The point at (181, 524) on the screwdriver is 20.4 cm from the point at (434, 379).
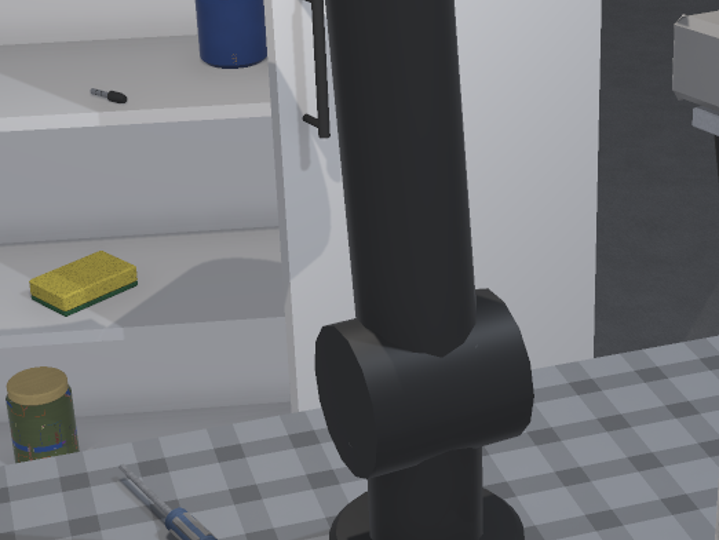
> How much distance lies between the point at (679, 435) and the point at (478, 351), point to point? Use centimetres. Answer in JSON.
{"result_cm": 25.1}
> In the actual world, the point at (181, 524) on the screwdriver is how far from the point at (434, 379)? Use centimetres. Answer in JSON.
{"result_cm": 20.4}
